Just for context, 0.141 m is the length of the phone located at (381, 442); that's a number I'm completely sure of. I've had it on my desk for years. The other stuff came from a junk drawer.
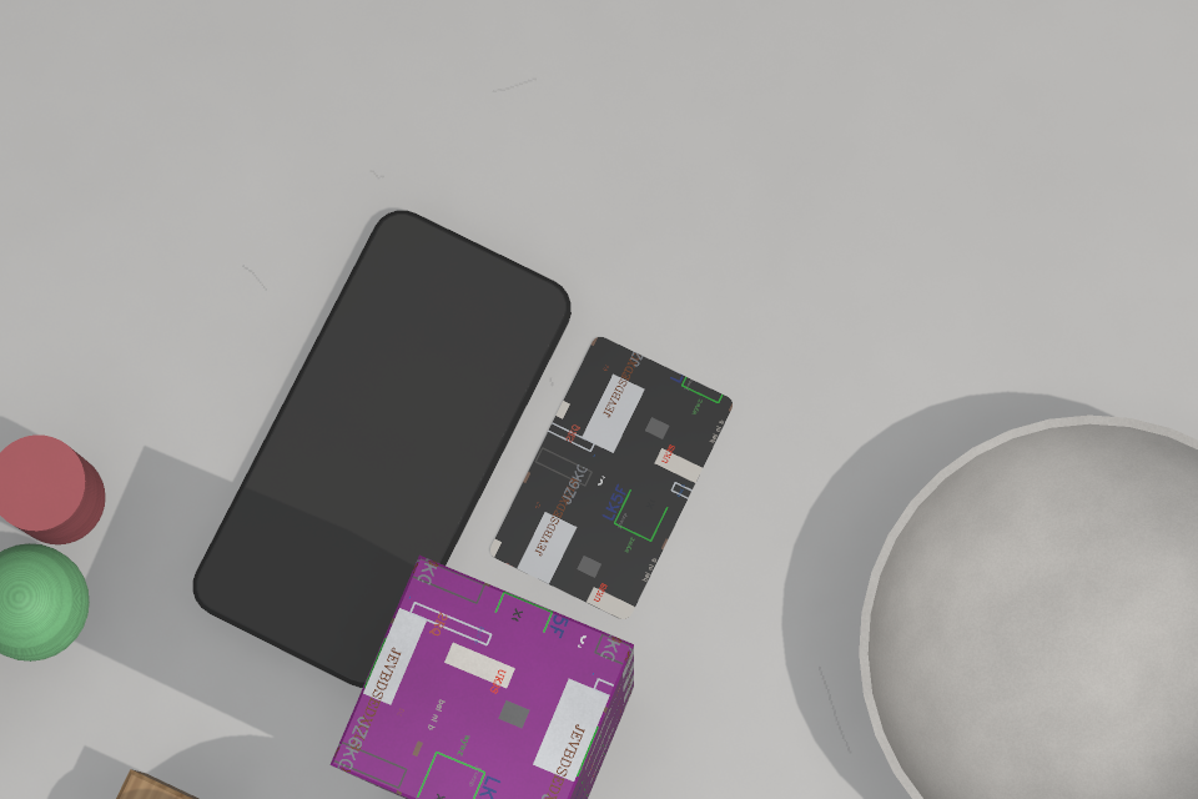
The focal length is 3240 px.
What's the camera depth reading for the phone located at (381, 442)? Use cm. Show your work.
Real span ≈ 14.1 cm (your figure)
Opposite edges: (279, 648), (486, 248)
Apparent span = sqrt((486 - 279)^2 + (648 - 248)^2) = 450 px
Depth = focal length * real span / apparent span = 3240 * 14.1 / 450 = 101.5 cm
